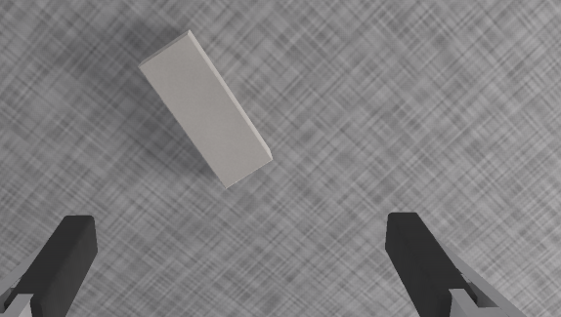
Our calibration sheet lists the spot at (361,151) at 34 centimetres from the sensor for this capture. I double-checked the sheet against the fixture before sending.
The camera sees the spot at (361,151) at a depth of 34 centimetres.
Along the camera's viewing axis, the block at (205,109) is 29.8 centimetres out.
